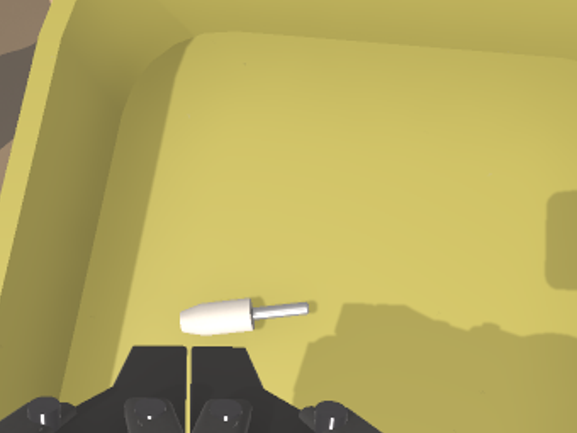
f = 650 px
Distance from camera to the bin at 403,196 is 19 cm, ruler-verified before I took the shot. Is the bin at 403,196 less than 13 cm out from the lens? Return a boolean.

False

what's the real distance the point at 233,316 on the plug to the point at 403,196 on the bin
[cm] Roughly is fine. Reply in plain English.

I get 6 cm.

